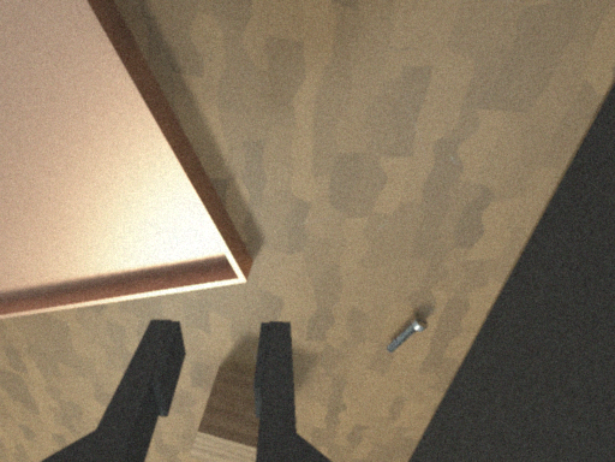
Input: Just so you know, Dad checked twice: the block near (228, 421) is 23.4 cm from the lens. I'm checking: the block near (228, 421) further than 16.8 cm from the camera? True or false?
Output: true
